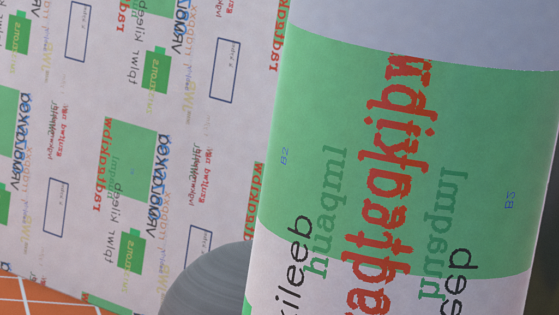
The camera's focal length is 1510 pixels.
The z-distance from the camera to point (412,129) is 0.37 meters.
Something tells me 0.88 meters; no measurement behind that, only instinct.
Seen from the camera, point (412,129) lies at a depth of 0.37 meters.
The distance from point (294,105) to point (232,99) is 0.179 meters.
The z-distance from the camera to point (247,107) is 0.563 meters.
